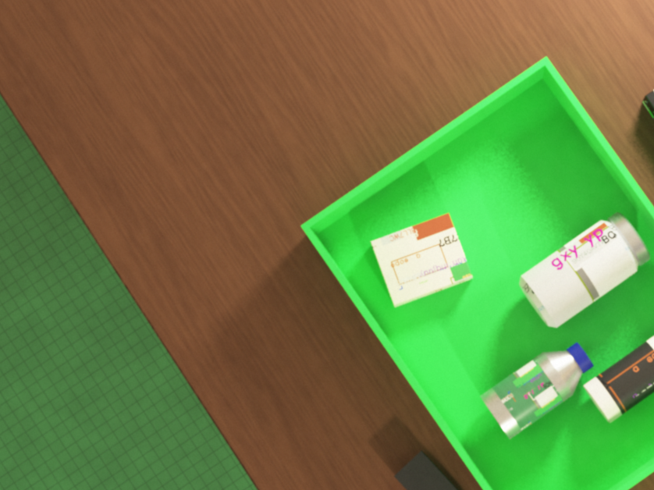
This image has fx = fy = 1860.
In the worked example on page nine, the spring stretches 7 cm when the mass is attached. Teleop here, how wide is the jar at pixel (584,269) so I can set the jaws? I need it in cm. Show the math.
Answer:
Depth ≈ 187.2 cm
Edges: (566, 243), (603, 295)
Size in pixels = √((603 − 566)² + (295 − 243)²) = 64 px
Physical size = depth × size in pixels ÷ focal length = 187.2 × 64 ÷ 1860 = 6.4 cm
